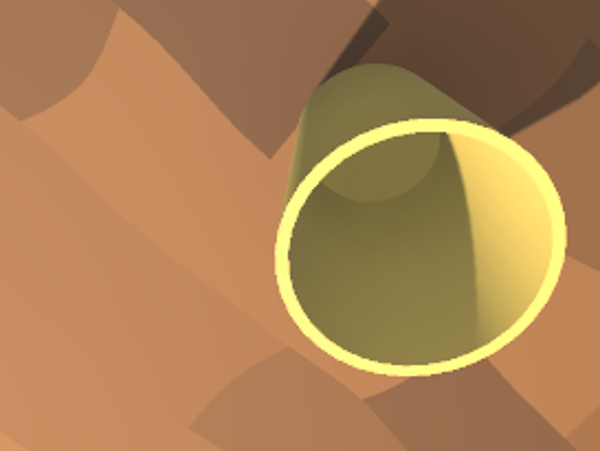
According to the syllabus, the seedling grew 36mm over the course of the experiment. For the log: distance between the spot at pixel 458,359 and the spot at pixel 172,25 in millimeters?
A string stretched from the spot at pixel 458,359 to the spot at pixel 172,25 would measure 124mm.

